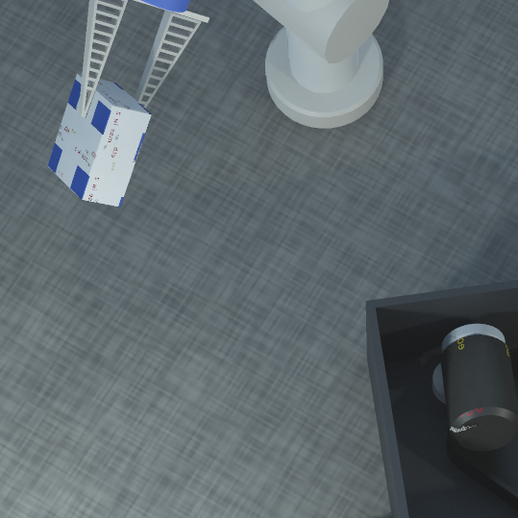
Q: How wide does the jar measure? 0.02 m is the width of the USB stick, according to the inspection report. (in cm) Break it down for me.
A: Distance: about 191.2 cm
Edges: (444, 392), (513, 382)
Size in the image = sqrt((513 - 444)^2 + (392 - 382)^2) = 70 px
Focal length: about 1850 px
True size = distance * size in the image / focal length = 191.2 * 70 / 1850 = 7.2 cm
